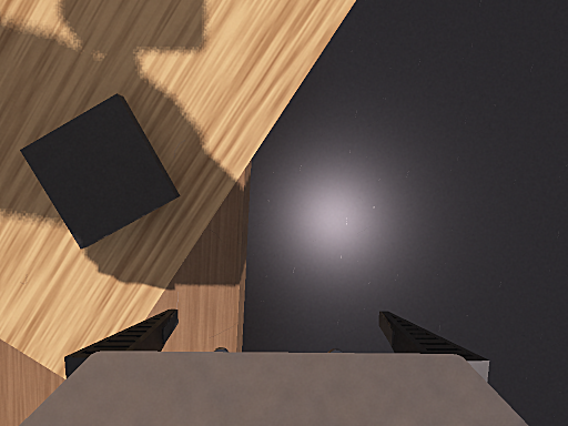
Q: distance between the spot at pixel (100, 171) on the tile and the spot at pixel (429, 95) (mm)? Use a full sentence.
The 3D distance between the spot at pixel (100, 171) on the tile and the spot at pixel (429, 95) comes to 1097 millimeters.
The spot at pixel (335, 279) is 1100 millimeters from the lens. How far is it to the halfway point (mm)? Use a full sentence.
That comes to 550 millimeters.
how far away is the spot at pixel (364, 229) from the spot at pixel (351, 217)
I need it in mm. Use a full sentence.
The 3D distance between the spot at pixel (351, 217) and the spot at pixel (364, 229) comes to 56 millimeters.
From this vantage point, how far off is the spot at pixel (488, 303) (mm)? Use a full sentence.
Measured from the camera, the spot at pixel (488, 303) is 1101 millimeters away.
